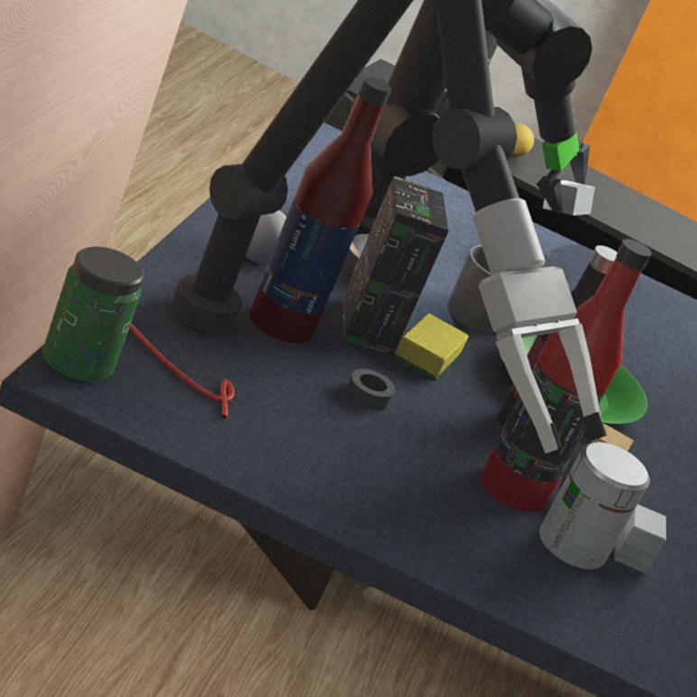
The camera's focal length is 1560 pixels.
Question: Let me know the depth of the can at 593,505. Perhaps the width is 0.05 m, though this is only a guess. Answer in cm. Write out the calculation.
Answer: Actual size ≈ 7.2 cm
Edges: (561, 488), (625, 524)
Apparent size = √((625 − 561)² + (524 − 488)²) = 73 px
Distance from the camera = focal length × actual size / apparent size = 1560 × 7.2 / 73 = 153.9 cm
